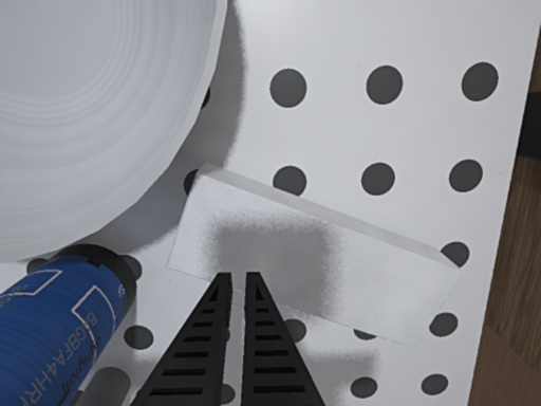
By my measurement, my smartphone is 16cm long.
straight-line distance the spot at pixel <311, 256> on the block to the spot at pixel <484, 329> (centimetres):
151.2
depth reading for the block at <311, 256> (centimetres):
15.7
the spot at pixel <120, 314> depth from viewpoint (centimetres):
17.2
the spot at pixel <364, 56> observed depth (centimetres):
15.9
